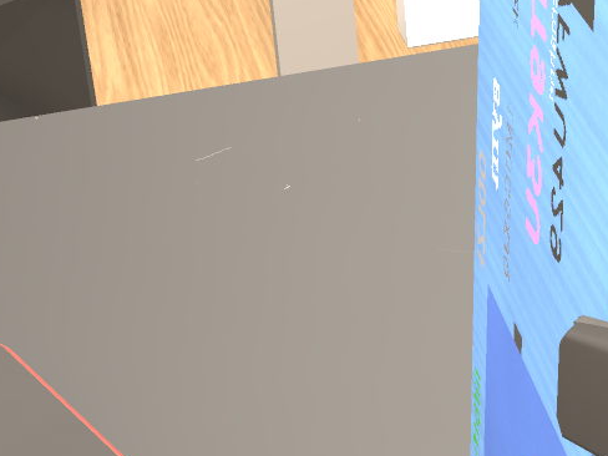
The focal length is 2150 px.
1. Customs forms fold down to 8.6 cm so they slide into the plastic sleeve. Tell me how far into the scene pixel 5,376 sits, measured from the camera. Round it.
56 cm
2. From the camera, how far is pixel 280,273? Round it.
61 cm
